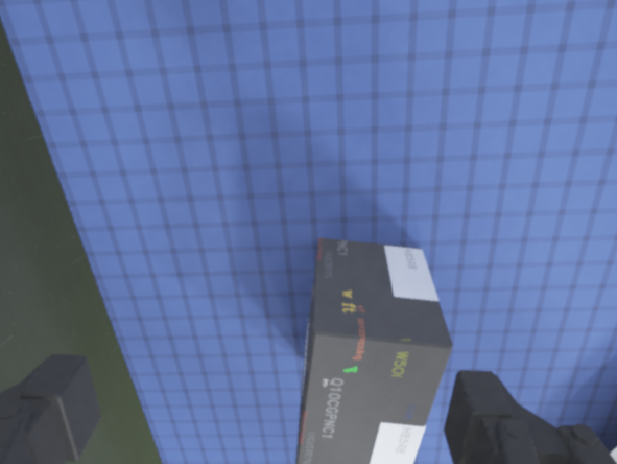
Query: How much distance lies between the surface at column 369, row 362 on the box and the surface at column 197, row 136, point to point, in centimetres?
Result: 10.2 cm
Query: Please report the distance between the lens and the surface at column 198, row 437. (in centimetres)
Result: 25.8 cm
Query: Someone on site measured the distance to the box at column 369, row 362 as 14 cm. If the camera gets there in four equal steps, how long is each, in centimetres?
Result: 3.5 cm
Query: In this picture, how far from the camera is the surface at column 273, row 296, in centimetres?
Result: 20.2 cm
